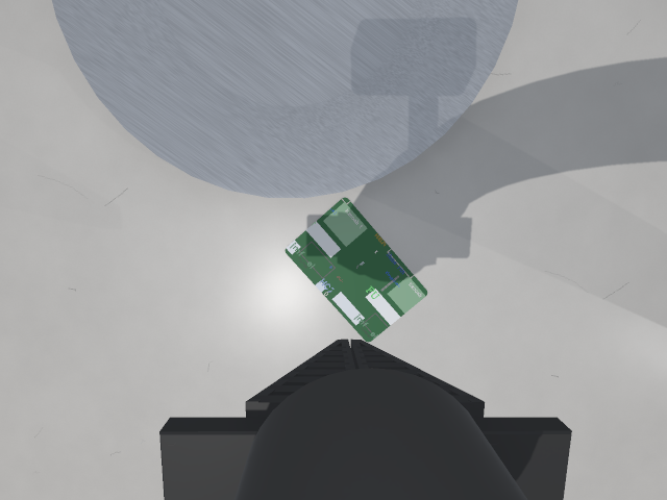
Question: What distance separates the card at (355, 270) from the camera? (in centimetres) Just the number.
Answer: 21.8

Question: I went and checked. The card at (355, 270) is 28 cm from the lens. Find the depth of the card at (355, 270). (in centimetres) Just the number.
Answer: 28

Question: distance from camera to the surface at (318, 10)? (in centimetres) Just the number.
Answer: 24.8

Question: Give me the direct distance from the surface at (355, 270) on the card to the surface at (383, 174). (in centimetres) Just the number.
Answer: 8.2

